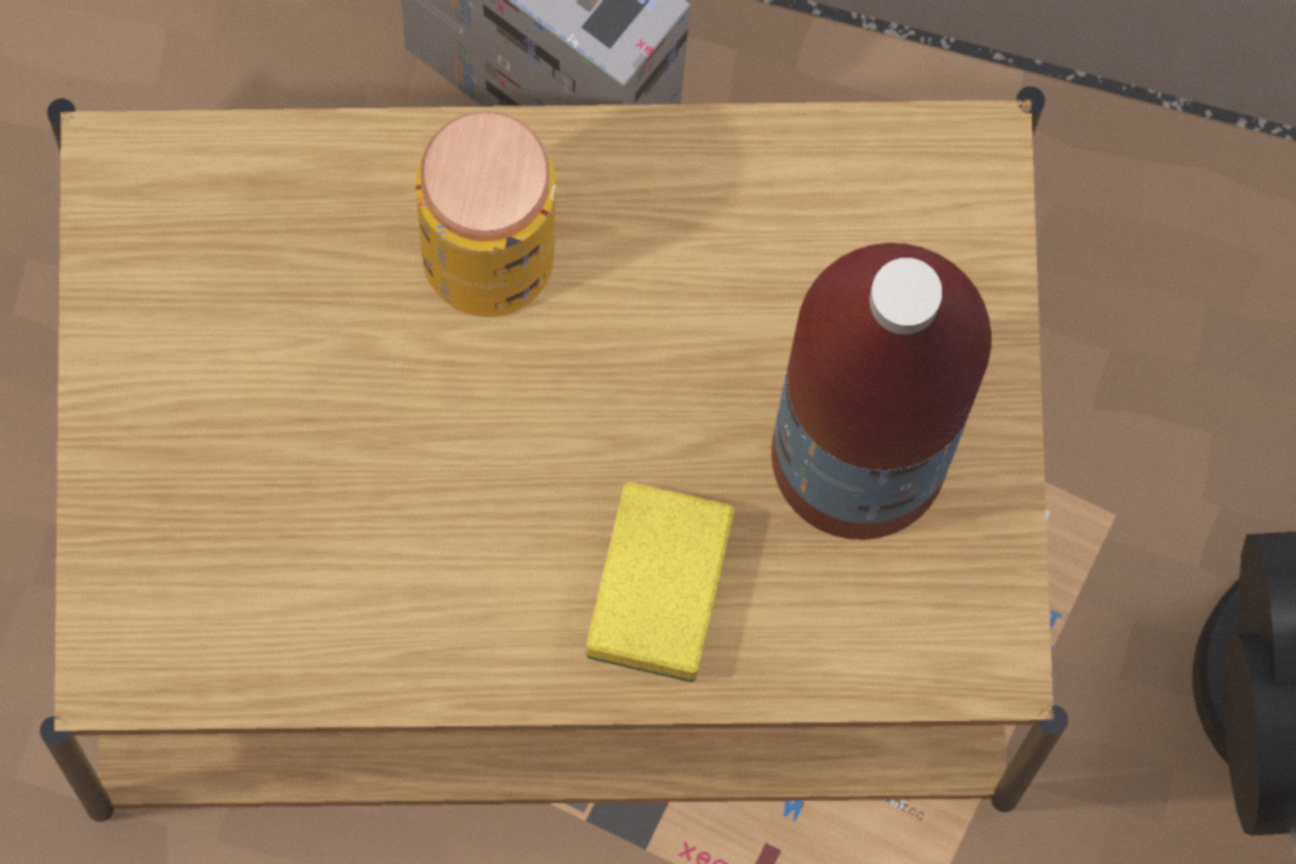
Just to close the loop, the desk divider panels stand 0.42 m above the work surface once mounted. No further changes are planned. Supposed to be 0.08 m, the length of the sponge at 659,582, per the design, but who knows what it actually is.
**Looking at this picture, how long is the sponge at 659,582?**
about 0.09 m

